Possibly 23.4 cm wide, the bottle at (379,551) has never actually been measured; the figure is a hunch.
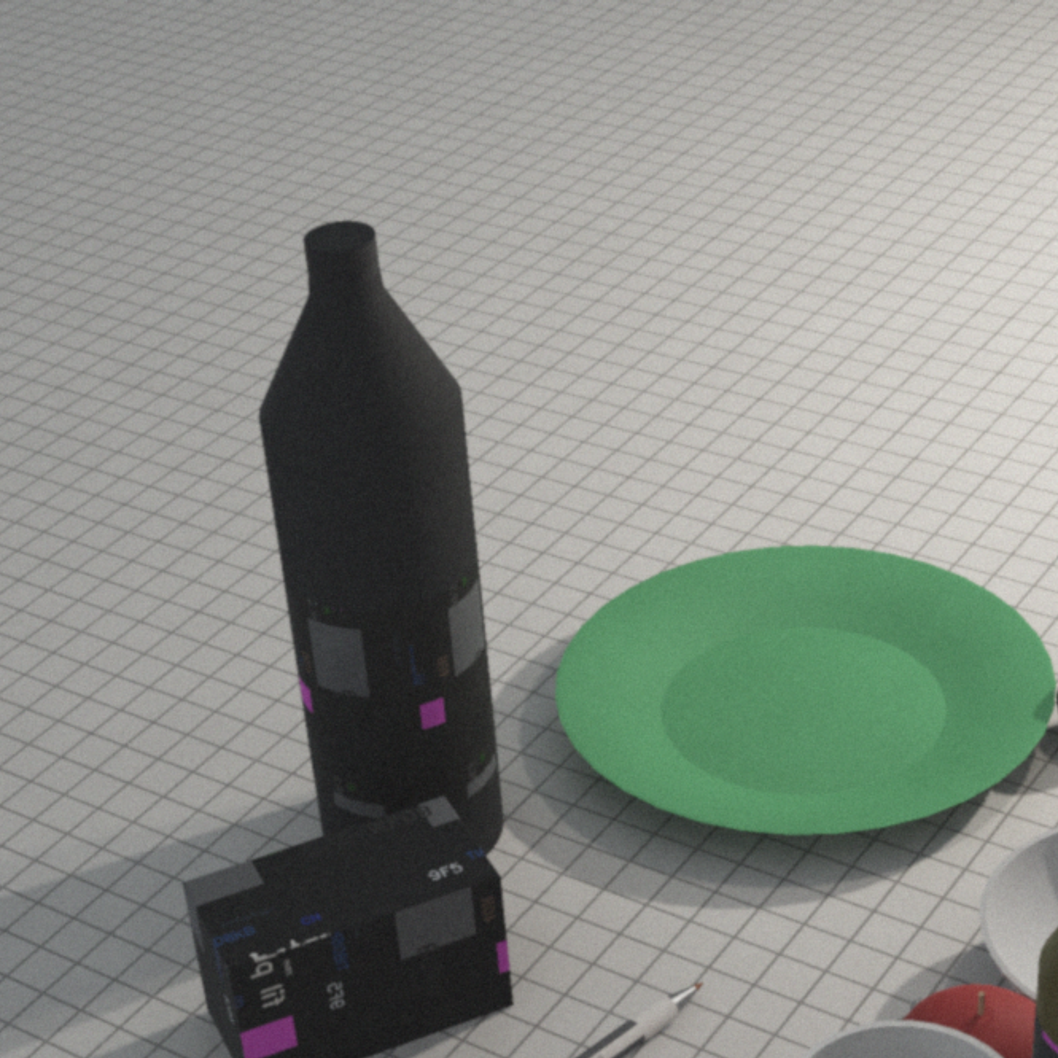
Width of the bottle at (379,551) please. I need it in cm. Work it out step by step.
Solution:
Distance from the camera ≈ 106.6 cm
Endpoints: (278, 551), (475, 531)
Span in the image = sqrt((475 - 278)^2 + (551 - 531)^2) = 198 px
Focal length ≈ 2450 px
Real span = distance from the camera * span in the image / focal length = 106.6 * 198 / 2450 = 8.6 cm
